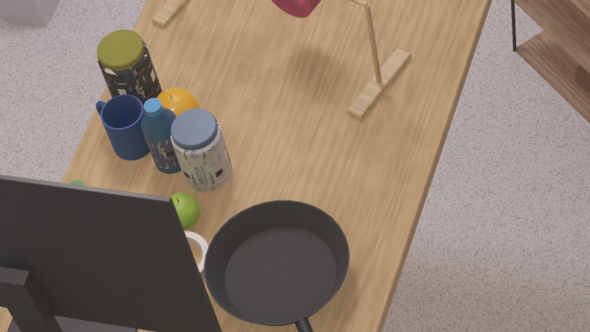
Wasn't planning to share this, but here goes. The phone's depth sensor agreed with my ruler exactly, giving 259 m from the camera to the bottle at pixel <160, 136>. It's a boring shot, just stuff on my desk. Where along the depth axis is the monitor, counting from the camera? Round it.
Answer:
227 cm.
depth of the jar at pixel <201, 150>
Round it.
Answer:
255 cm.
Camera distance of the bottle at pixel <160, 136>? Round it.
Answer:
259 m can't be right. It looks like about 259 cm.
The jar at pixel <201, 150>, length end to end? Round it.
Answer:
15 cm.
